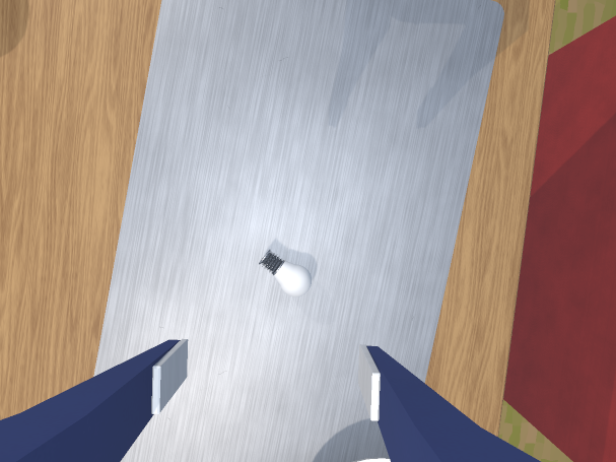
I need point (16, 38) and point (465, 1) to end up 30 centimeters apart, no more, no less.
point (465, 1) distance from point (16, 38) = 40 centimeters
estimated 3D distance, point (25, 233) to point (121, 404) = 33.2 centimeters
